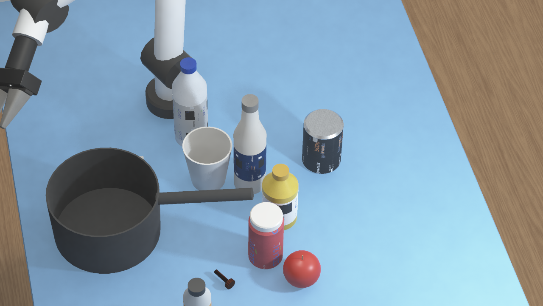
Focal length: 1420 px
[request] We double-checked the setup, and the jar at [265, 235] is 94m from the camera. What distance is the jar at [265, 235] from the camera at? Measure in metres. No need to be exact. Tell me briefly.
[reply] Roughly 2.5m. The 94m figure must have the wrong number or unit.
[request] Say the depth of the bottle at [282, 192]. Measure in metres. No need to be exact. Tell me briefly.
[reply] Around 2.5m.
